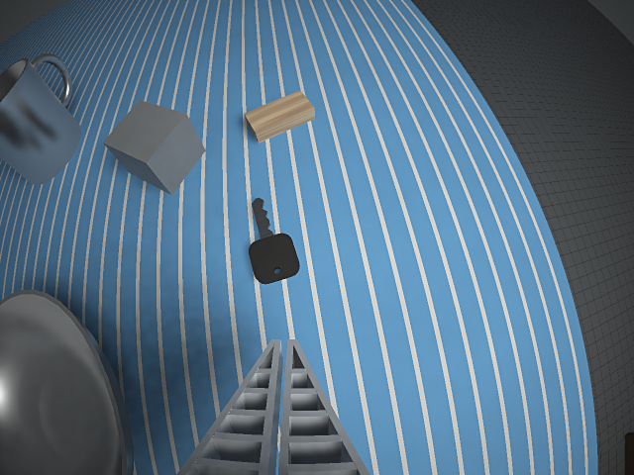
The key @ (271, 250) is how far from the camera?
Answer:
About 18.9 cm.
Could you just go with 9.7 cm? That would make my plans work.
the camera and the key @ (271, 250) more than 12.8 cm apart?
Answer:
Yes
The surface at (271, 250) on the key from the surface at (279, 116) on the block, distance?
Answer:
Looks like 10.1 cm.
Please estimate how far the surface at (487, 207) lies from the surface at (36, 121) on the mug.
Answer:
Close to 36.4 cm.
